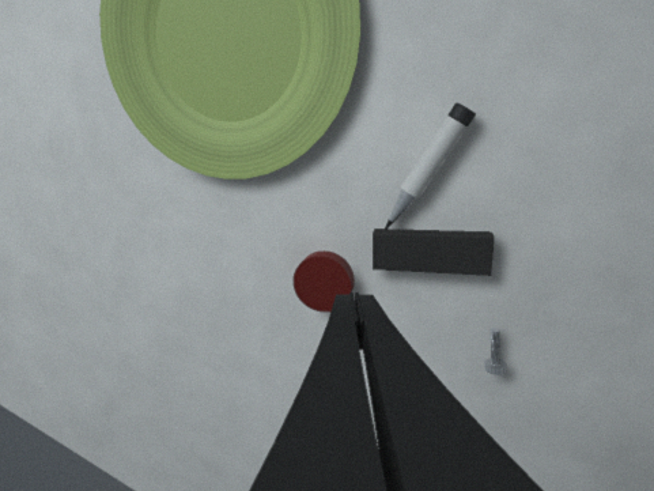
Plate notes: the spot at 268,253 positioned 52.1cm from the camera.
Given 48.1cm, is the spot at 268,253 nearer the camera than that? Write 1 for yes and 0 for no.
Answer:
0
